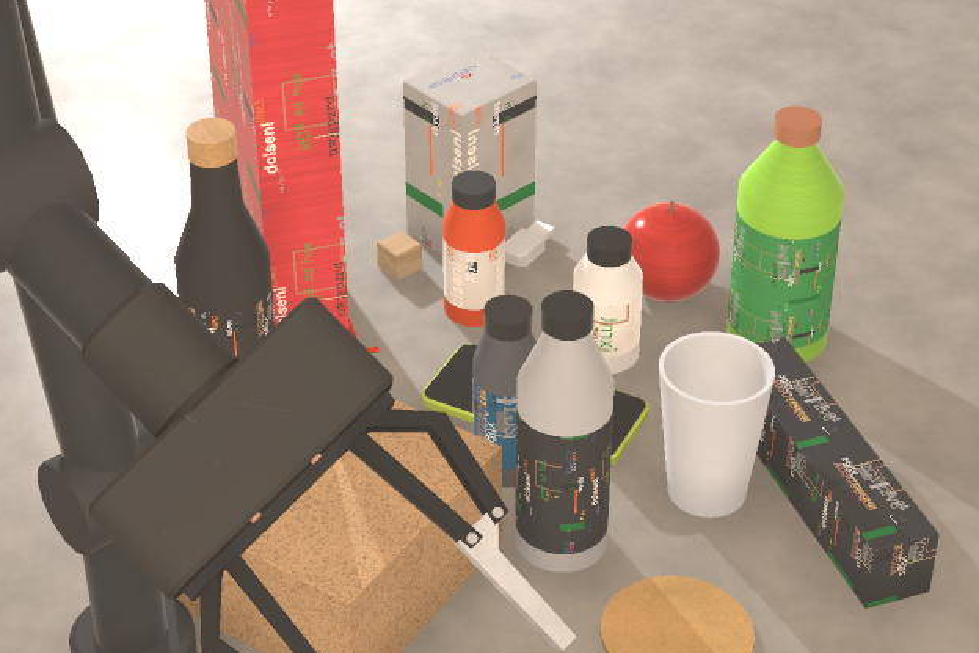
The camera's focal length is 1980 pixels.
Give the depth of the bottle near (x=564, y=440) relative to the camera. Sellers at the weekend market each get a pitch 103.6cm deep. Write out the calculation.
Real size ≈ 5.4 cm
Endpoints: (516, 431), (610, 432)
Apparent size = √((610 - 516)² + (432 - 431)²) = 94 px
Depth = focal length × real size / apparent size = 1980 × 5.4 / 94 = 113.7 cm
